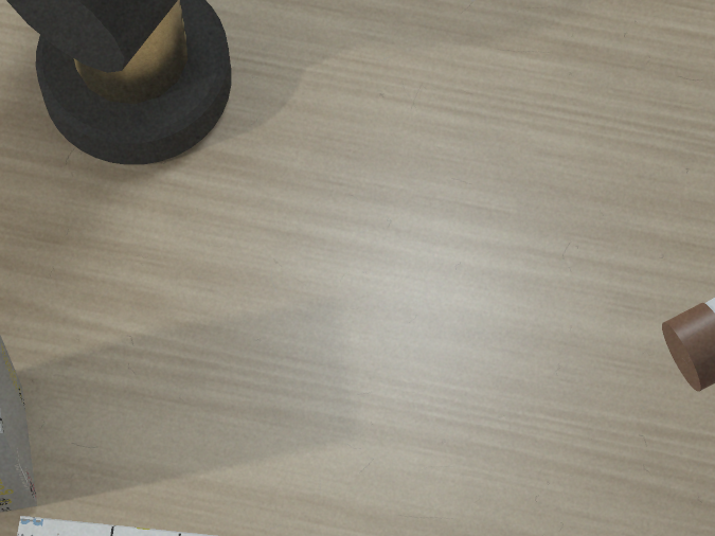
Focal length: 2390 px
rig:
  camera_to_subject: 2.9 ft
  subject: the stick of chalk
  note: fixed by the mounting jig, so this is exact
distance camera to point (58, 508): 4.1 ft
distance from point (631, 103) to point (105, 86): 1 ft
